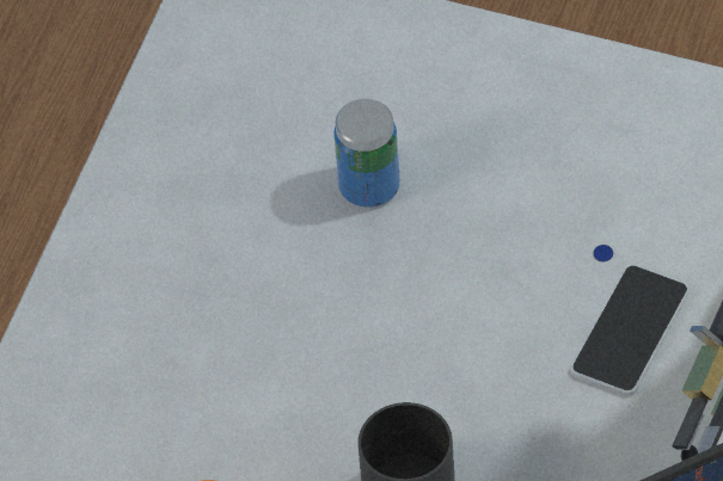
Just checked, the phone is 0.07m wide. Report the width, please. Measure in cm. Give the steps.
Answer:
Actual size ≈ 7.0 cm (your figure)
Answer: 7.0 cm
